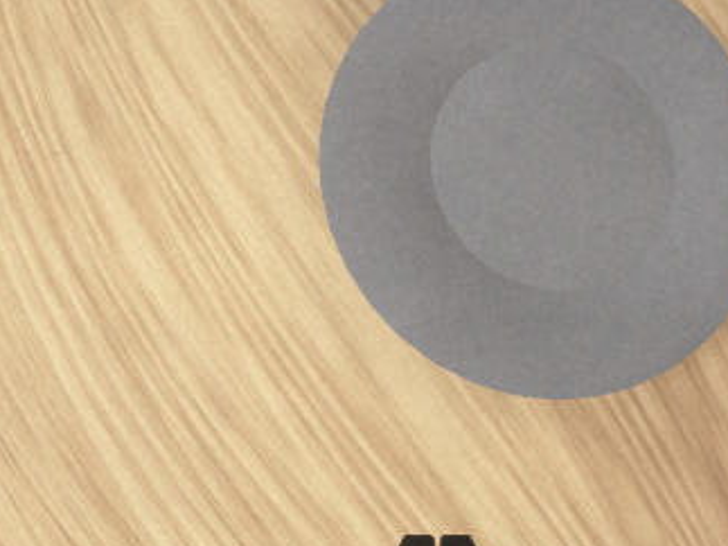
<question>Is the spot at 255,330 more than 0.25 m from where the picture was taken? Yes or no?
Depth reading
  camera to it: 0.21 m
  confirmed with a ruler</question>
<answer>No.</answer>
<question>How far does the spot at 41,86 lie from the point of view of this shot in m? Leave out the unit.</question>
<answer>0.22</answer>
